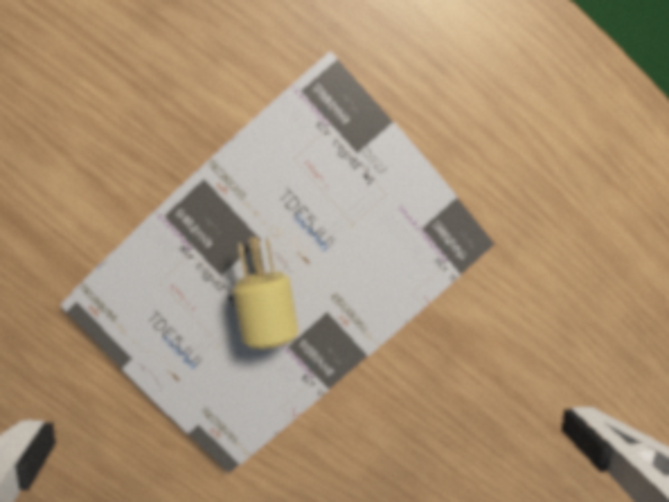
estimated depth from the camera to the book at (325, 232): 34.7 cm
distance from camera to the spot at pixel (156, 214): 33.7 cm
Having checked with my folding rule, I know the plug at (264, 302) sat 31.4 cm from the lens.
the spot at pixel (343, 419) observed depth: 37.3 cm
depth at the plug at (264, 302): 31.4 cm
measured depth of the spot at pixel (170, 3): 33.2 cm
